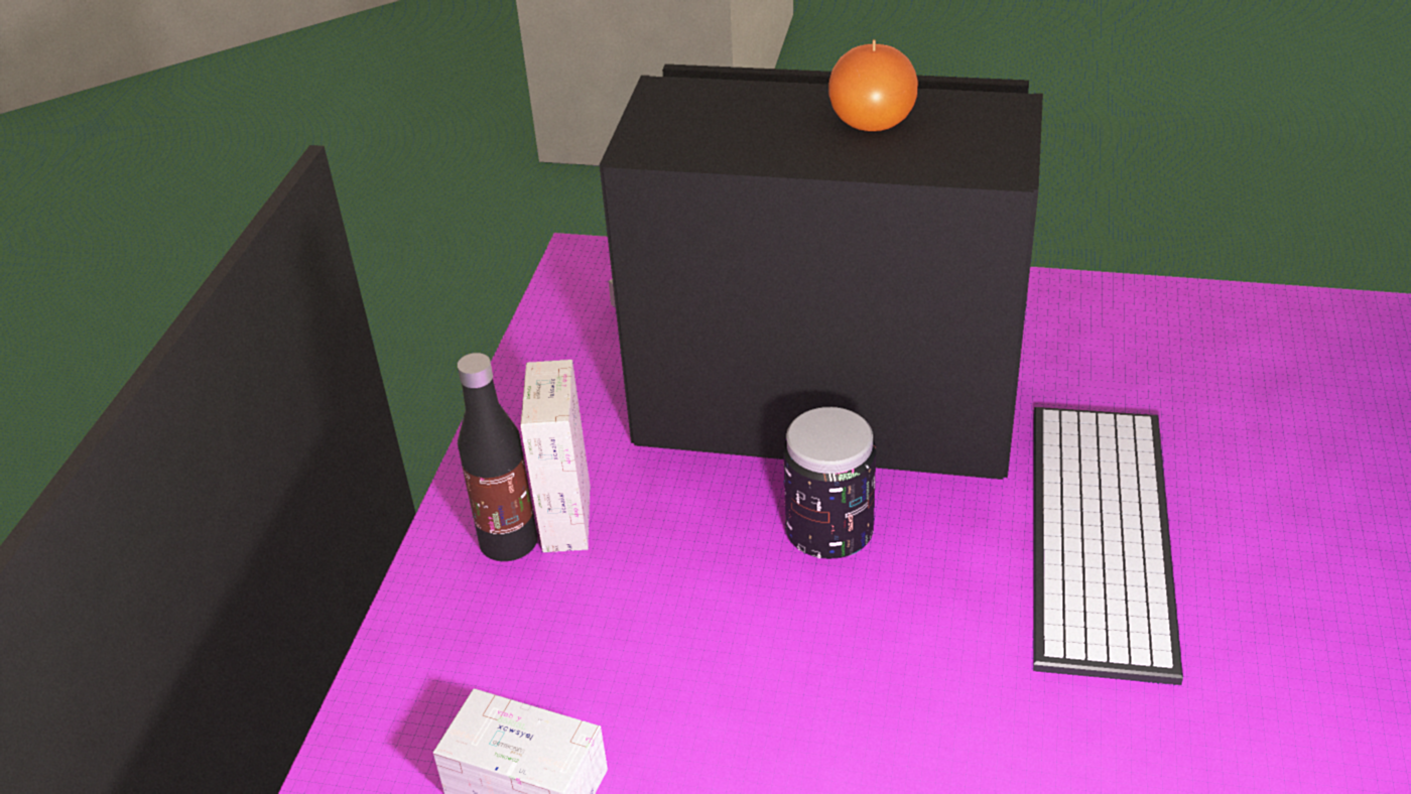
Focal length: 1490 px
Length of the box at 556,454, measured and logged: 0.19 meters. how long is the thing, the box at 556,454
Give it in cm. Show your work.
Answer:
Real size ≈ 19.0 cm (given)
No estimate is needed, so the answer is 19.0 cm.
